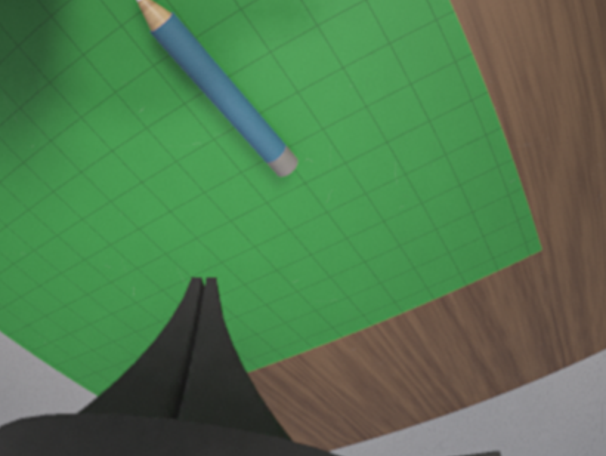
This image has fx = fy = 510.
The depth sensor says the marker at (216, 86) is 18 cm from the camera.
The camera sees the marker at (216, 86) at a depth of 18 cm.
